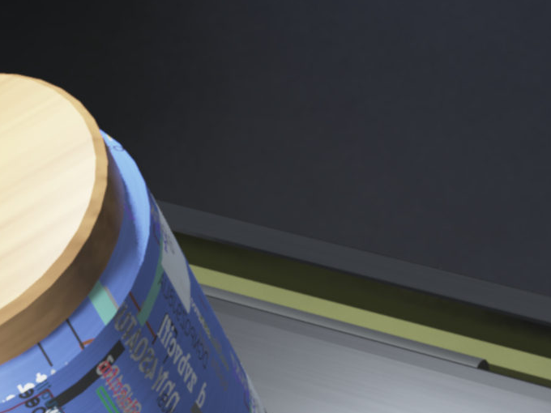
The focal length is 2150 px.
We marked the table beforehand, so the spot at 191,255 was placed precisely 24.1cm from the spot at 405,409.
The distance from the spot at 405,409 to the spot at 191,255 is 24.1cm.
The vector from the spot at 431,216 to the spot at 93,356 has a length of 140.4cm.
